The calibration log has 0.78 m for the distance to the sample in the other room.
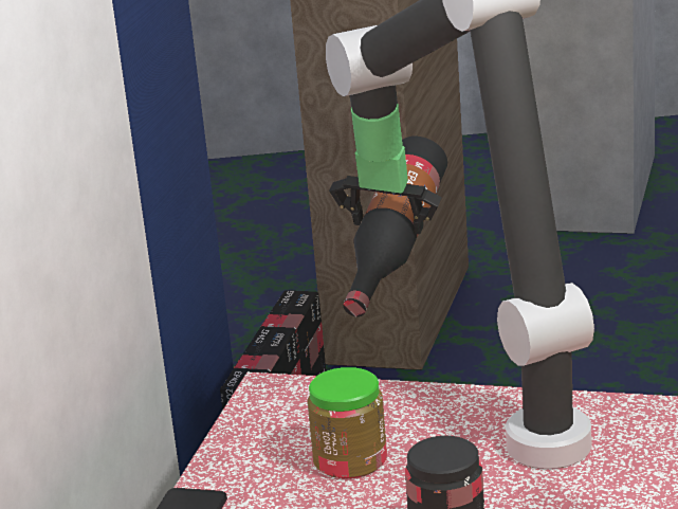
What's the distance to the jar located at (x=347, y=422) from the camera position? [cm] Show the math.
Actual size ≈ 8.4 cm
Edge pixels: (310, 426), (384, 419)
Size in the image = sqrt((384 - 310)^2 + (426 - 419)^2) = 74 px
Focal length ≈ 1710 px
Depth = focal length * actual size / size in the image = 1710 * 8.4 / 74 = 194.1 cm
